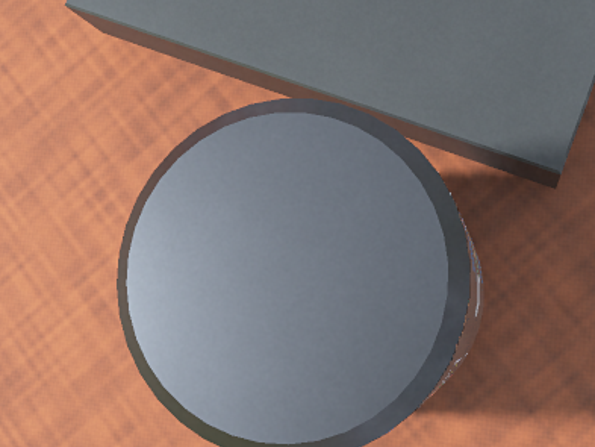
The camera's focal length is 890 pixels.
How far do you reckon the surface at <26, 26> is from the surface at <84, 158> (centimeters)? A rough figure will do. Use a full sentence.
Measured point to point, the surface at <26, 26> and the surface at <84, 158> are 5 cm apart.
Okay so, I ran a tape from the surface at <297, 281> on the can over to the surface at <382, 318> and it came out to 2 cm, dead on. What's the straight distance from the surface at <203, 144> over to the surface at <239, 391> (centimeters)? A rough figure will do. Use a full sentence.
Taking depth into account, the surface at <203, 144> and the surface at <239, 391> are 5 cm apart.
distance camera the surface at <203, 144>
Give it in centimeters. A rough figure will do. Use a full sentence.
In camera coordinates, the surface at <203, 144> has a depth of 20 cm.
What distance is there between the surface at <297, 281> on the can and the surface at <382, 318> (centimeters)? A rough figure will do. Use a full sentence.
A string stretched from the surface at <297, 281> on the can to the surface at <382, 318> would measure 2 cm.
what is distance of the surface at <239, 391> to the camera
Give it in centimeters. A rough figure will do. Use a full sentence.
The distance between the lens and the surface at <239, 391> is 19 cm.
